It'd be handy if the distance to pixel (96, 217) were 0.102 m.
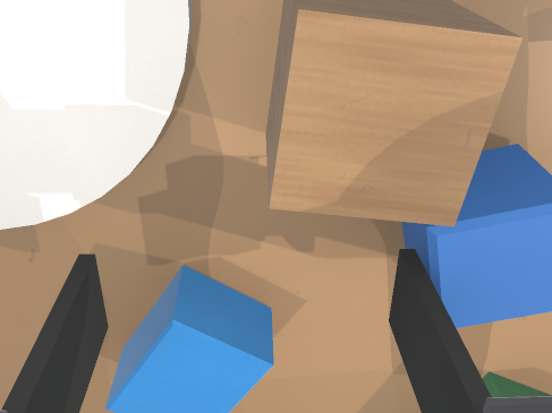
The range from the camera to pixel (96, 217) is 0.119 m.
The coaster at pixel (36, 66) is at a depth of 0.097 m.
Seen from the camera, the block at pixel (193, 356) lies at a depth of 0.115 m.
